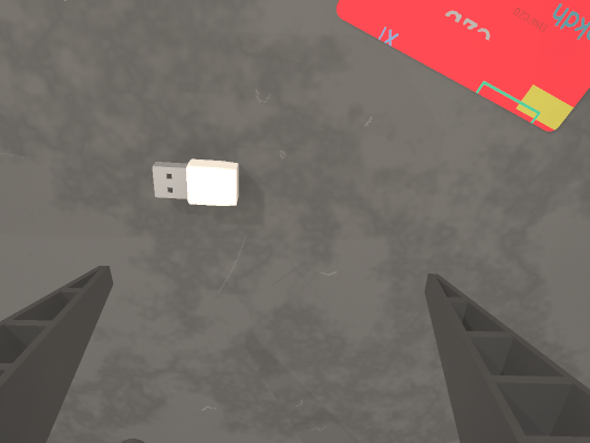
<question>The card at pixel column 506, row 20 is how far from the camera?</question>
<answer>14.4 cm</answer>
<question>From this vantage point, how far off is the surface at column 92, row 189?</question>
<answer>17.4 cm</answer>
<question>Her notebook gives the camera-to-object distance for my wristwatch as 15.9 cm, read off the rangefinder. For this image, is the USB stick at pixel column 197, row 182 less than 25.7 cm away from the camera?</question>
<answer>yes</answer>
